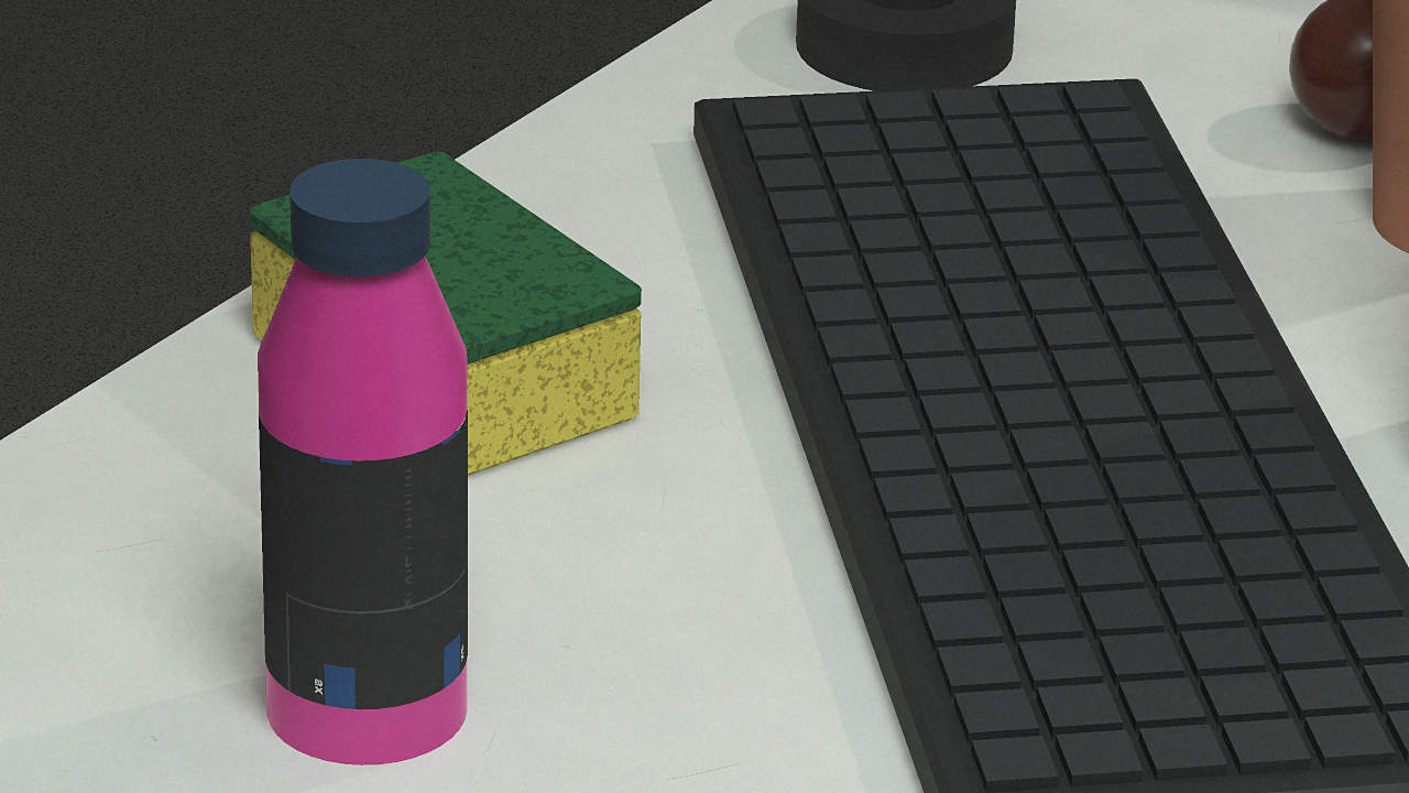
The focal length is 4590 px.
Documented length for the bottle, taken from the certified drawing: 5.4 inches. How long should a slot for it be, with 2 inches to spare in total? 7.4 inches
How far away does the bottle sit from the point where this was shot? 38.7 inches
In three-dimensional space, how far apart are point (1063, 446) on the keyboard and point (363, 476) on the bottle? 8.2 inches
